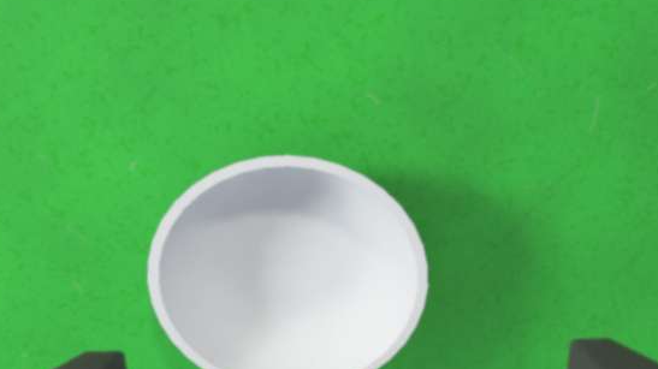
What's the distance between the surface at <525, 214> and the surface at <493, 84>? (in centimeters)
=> 4.5
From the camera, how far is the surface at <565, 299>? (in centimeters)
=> 23.1
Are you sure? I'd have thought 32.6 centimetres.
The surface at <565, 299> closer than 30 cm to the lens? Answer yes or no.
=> Yes.
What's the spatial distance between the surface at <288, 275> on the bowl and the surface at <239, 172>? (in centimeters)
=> 4.8
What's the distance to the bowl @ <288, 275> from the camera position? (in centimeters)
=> 22.3
